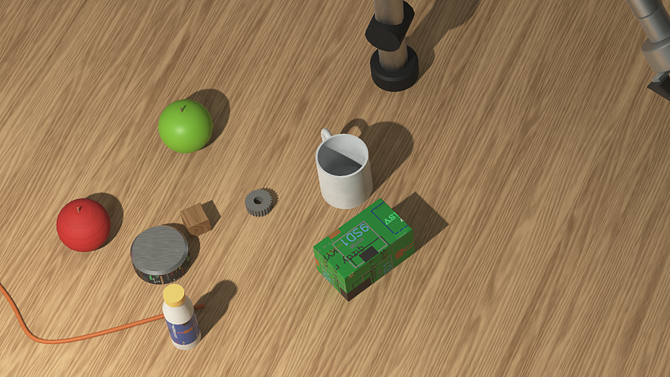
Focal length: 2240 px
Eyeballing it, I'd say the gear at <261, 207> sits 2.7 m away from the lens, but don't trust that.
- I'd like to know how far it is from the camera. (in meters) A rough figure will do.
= 3.3
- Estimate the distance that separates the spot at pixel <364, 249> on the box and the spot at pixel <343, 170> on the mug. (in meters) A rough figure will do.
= 0.2
